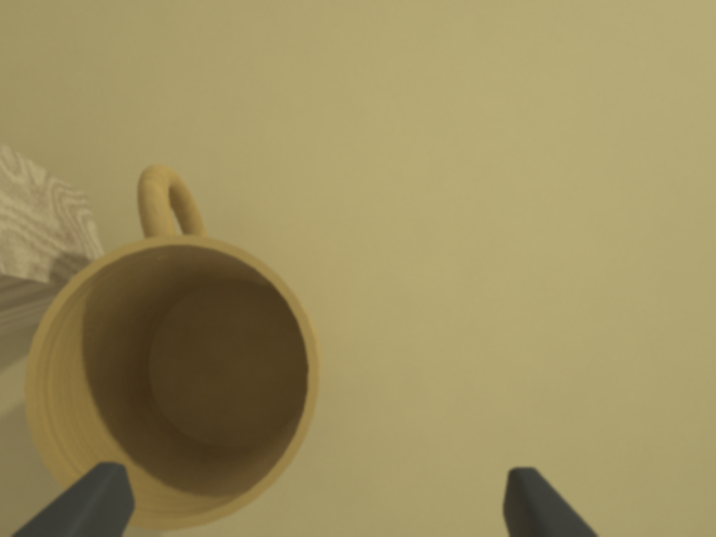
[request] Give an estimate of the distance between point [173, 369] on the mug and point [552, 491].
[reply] Looks like 18.4 cm.
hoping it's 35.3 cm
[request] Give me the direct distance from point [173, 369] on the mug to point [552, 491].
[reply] It's about 18.4 cm.
